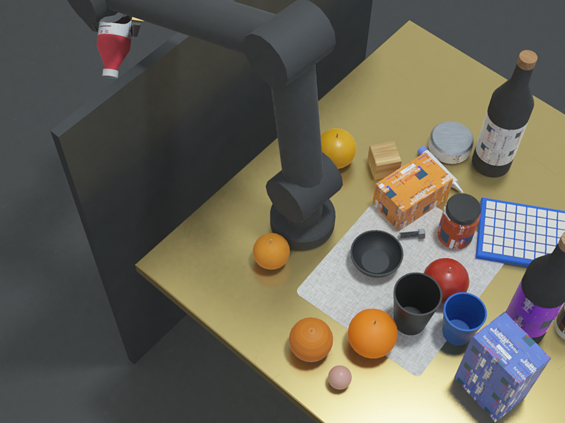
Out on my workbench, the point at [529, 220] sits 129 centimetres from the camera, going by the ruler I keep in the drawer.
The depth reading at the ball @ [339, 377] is 114 centimetres.
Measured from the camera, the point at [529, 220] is 129 centimetres away.
